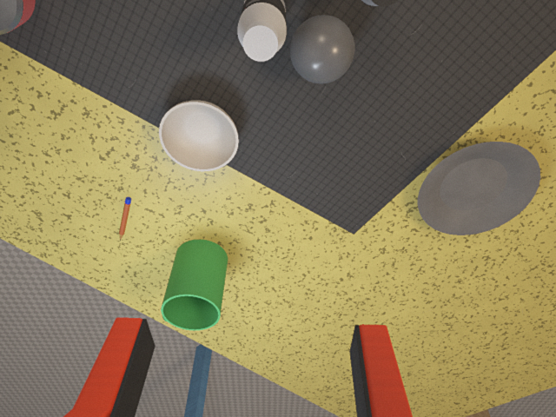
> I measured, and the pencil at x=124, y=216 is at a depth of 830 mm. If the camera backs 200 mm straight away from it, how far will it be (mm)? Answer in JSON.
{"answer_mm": 1030}
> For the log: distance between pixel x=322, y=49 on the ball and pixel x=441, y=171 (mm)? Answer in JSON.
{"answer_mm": 346}
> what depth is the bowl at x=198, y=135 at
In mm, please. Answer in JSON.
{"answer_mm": 718}
